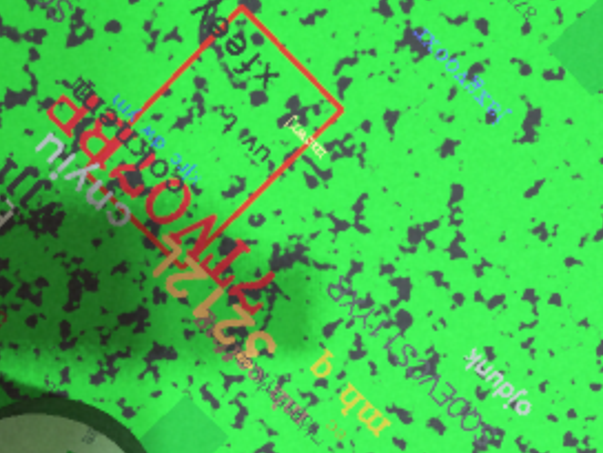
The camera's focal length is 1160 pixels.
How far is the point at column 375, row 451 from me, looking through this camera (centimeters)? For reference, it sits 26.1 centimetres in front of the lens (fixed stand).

26.1 centimetres.

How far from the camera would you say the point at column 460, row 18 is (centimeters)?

Approximately 24.6 centimetres.

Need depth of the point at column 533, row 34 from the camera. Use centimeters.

Approximately 24.6 centimetres.

